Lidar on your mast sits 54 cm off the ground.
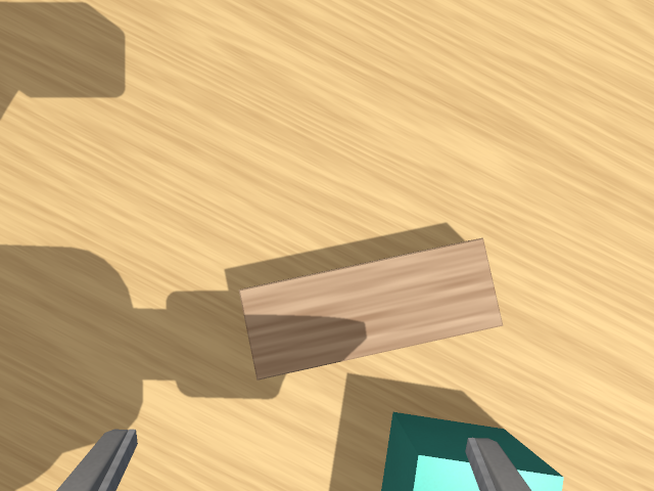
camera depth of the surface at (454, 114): 17.7 cm
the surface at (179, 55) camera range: 17.5 cm
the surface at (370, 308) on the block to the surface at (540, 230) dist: 7.2 cm
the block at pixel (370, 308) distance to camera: 15.4 cm
